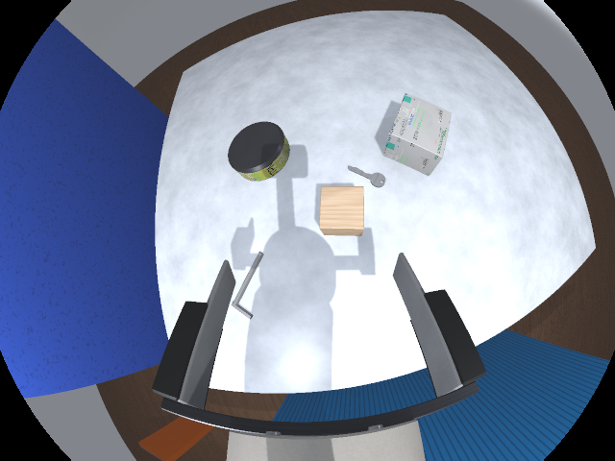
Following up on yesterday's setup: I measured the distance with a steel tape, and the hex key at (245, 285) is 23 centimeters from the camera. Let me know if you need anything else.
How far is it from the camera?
The hex key at (245, 285) sits 23 centimeters from the camera.

